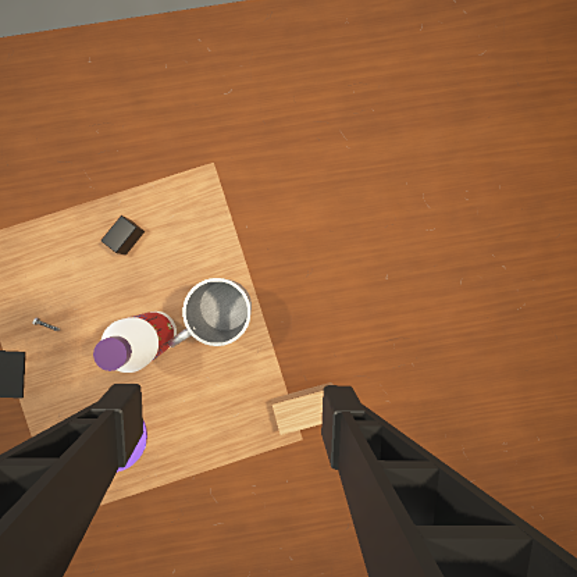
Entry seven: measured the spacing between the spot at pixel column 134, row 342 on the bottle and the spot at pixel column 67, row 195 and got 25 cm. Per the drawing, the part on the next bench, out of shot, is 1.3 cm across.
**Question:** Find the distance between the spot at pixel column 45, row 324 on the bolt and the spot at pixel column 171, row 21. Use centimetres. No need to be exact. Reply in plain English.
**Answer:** It comes to 43 cm.

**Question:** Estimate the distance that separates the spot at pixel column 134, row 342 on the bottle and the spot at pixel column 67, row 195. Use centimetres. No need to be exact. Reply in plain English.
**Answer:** The answer is 25 cm.

